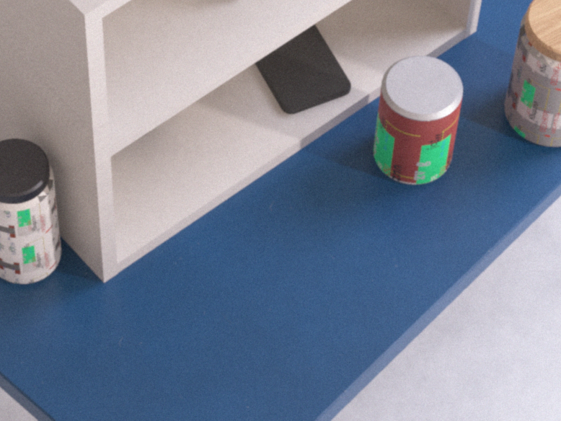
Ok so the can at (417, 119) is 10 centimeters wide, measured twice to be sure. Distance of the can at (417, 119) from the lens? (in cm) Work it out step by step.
True size = 10.0 cm (from the question)
Edge pixels: (378, 114), (457, 125)
Size in the image = √((457 − 378)² + (125 − 114)²) = 80 px
Focal length ≈ 2050 px
Depth = focal length × true size ÷ size in the image = 2050 × 10.0 ÷ 80 = 256.2 cm
